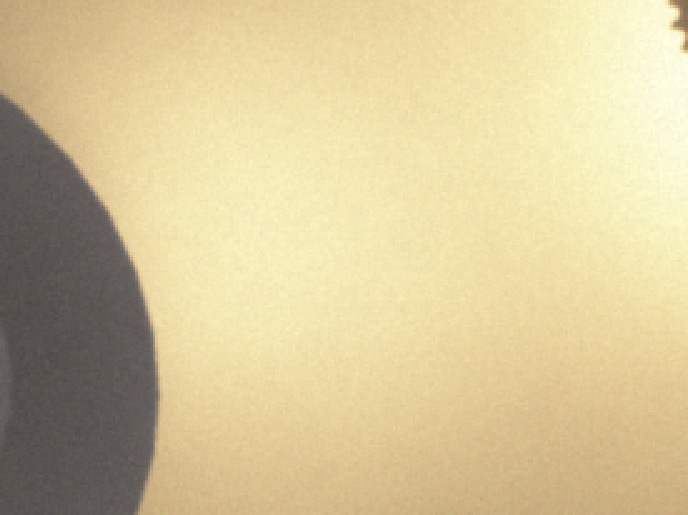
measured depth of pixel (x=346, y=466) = 47.2 cm.
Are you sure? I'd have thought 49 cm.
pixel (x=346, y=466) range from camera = 47.2 cm.
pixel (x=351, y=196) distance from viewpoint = 45.4 cm.
